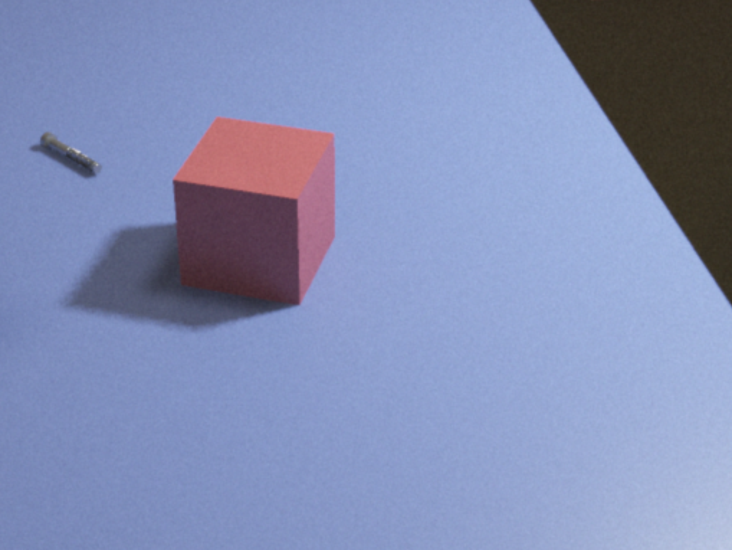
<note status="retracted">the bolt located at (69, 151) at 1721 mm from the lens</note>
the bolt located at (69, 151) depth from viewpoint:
551 mm
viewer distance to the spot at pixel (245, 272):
482 mm
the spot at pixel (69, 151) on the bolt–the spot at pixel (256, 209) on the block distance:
116 mm
